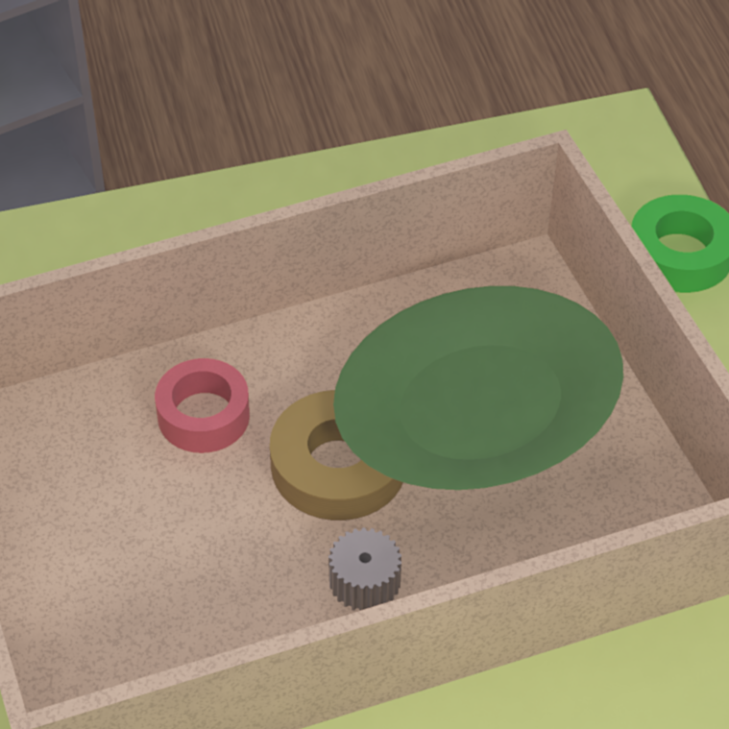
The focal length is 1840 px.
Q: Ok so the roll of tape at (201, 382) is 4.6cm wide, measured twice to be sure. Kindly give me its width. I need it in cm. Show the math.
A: Real span ≈ 4.6 cm (from the question)
No estimate is needed, so the answer is 4.6 cm.
